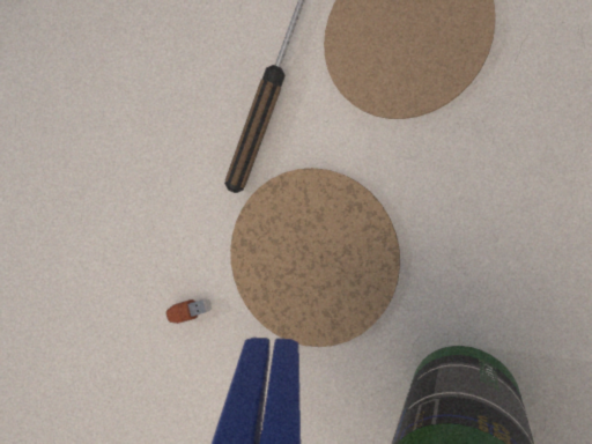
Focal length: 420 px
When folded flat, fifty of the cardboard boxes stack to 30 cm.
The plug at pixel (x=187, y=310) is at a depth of 26.7 cm.
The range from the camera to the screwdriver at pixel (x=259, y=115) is 24.1 cm.
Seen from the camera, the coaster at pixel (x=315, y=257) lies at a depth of 24.1 cm.
